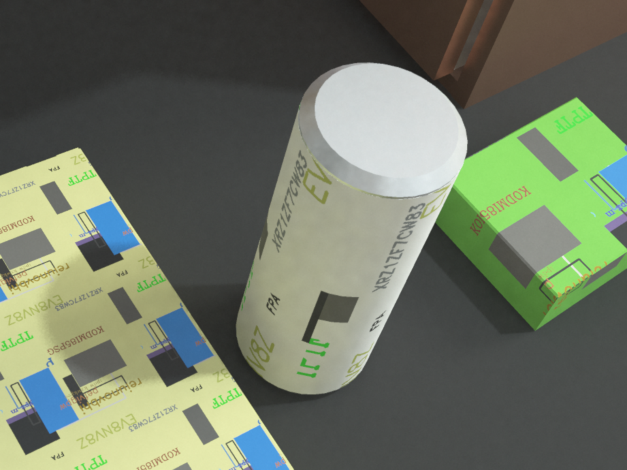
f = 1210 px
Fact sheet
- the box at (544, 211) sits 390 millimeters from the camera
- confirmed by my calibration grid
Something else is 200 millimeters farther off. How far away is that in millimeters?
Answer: 590 millimeters
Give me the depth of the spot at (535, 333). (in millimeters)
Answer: approx. 388 millimeters
